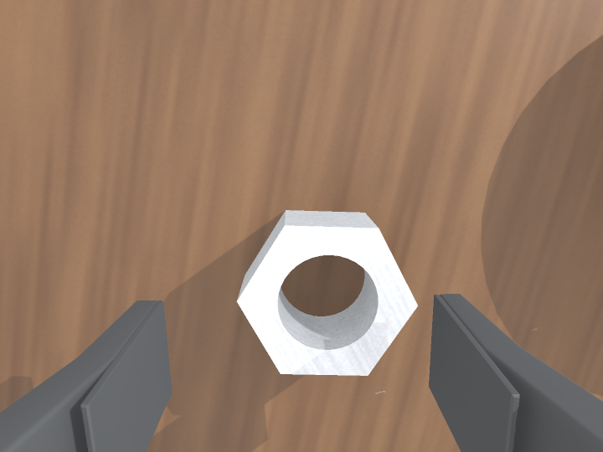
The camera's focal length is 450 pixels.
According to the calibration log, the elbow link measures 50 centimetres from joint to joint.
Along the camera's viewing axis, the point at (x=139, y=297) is 13 centimetres out.
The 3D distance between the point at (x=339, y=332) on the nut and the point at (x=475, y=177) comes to 6 centimetres.
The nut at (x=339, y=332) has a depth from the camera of 12 centimetres.
